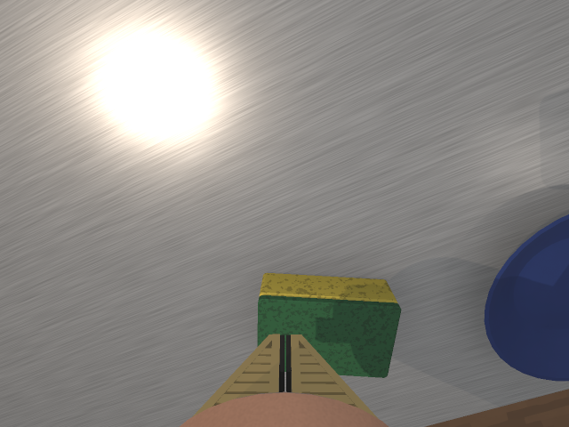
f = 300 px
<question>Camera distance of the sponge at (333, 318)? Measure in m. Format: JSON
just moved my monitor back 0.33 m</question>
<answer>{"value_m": 0.2}</answer>
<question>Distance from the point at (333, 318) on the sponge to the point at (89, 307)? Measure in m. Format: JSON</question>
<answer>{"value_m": 0.198}</answer>
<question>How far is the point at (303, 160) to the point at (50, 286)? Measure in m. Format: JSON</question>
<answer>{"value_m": 0.225}</answer>
